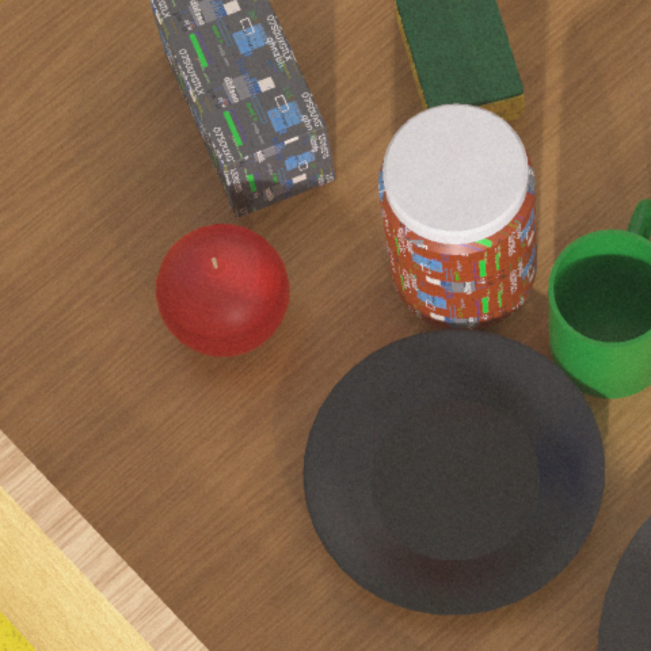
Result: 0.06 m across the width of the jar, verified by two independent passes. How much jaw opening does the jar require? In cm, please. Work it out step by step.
Real size ≈ 6.0 cm (given)
There's nothing to calculate: the width is 6.0 cm.
